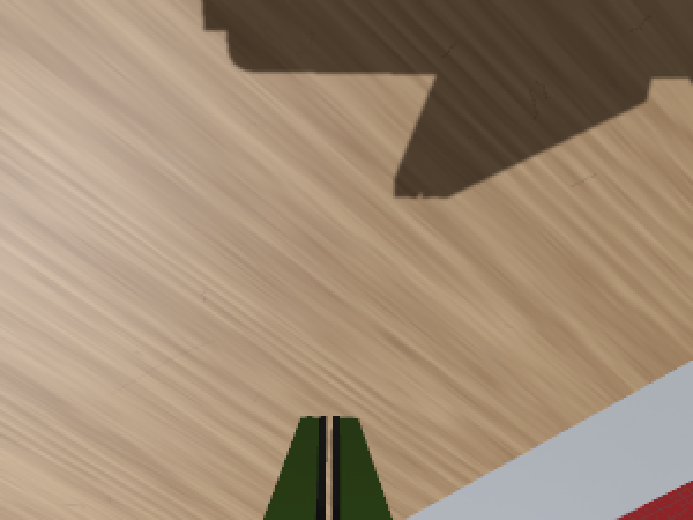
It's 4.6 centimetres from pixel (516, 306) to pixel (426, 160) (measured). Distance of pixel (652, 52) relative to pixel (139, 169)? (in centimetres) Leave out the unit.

10.4

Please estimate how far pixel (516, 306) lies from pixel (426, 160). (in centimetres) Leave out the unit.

4.6

